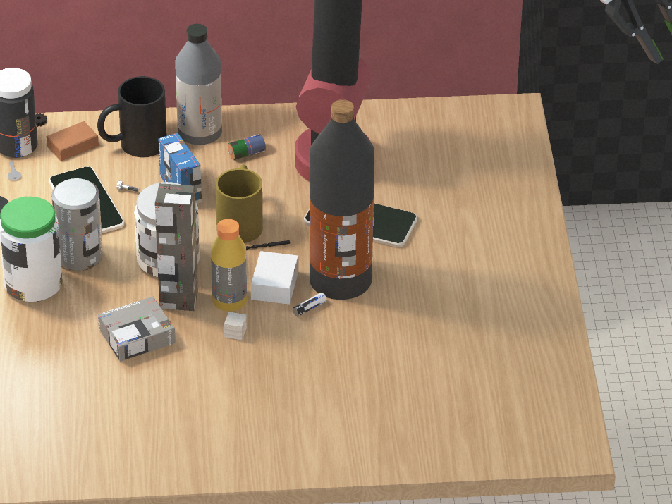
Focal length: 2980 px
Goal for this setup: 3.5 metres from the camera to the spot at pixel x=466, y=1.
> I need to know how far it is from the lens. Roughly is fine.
roughly 4.7 metres
